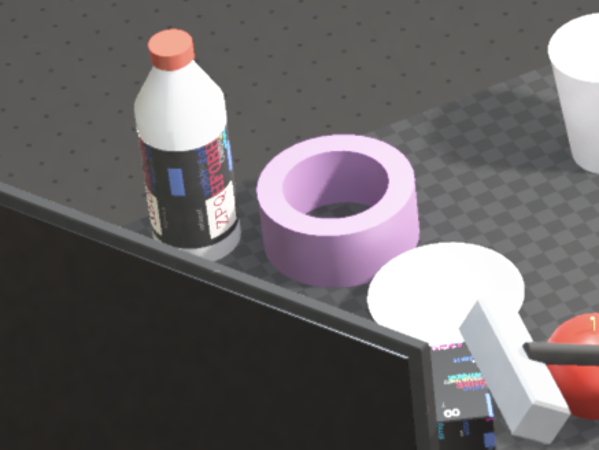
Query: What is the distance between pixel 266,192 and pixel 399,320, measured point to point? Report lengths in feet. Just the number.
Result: 0.5
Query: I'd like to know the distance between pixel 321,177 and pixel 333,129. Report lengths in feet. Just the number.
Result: 4.3
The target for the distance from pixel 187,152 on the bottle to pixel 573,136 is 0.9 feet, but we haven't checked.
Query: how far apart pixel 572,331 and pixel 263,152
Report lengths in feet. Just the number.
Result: 5
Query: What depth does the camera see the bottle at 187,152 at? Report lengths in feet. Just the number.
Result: 9.1
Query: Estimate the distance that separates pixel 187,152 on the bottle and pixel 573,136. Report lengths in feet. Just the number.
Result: 1
